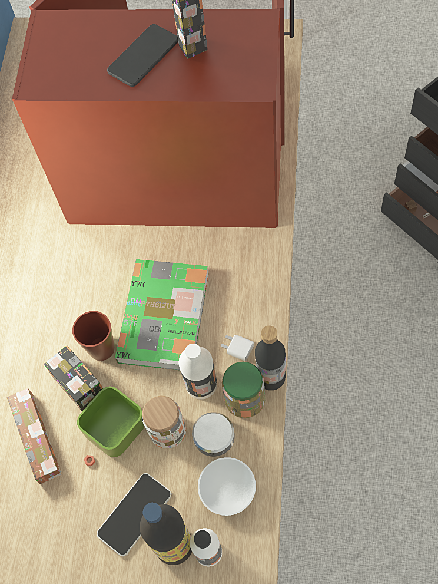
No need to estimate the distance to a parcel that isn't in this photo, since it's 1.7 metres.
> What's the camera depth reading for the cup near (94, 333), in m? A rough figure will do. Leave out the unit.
1.8
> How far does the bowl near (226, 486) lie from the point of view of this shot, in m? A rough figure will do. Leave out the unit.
1.7
